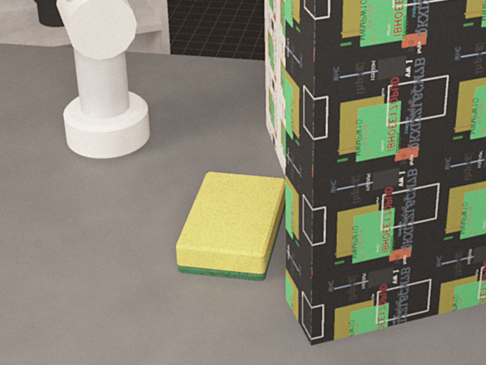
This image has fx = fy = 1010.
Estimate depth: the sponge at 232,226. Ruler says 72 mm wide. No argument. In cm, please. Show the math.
Actual span ≈ 7.2 cm (given)
Opposite edges: (186, 221), (278, 230)
Span in the image = √((278 − 186)² + (230 − 221)²) = 92 px
Depth = focal length × actual span ÷ span in the image = 1010 × 7.2 ÷ 92 = 79.0 cm
